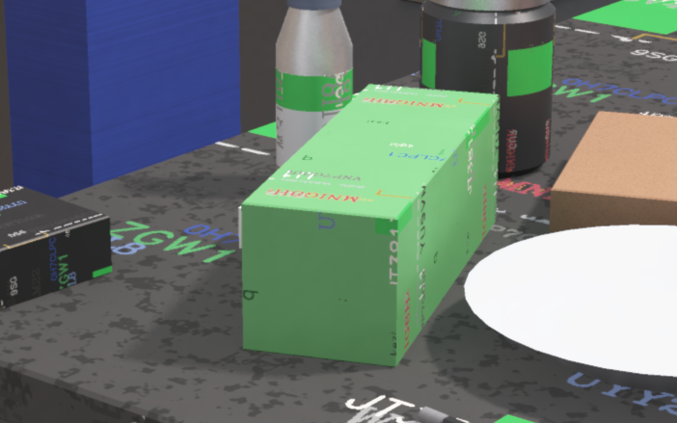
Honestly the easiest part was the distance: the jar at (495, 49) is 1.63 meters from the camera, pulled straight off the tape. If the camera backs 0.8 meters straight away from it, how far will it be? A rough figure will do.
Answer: 2.43 meters.
